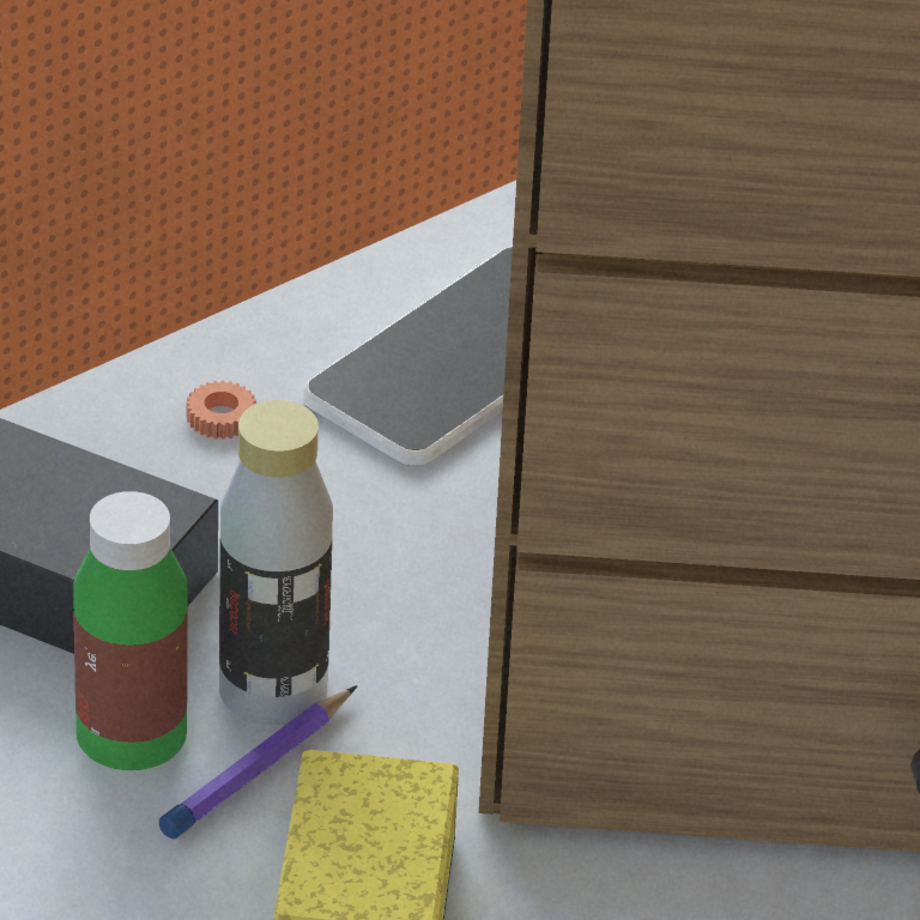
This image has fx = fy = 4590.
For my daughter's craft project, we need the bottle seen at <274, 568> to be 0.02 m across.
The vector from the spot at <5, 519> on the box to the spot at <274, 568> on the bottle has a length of 0.14 m.
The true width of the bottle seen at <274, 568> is 0.04 m.
